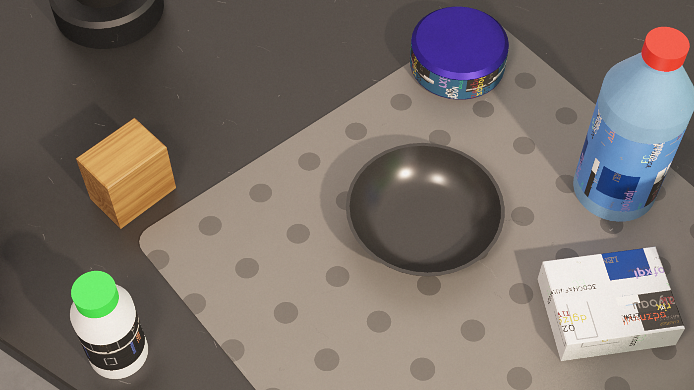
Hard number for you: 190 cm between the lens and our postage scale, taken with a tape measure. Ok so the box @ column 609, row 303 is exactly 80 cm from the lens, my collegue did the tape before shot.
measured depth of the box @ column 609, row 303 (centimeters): 80
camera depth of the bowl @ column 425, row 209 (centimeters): 87.6
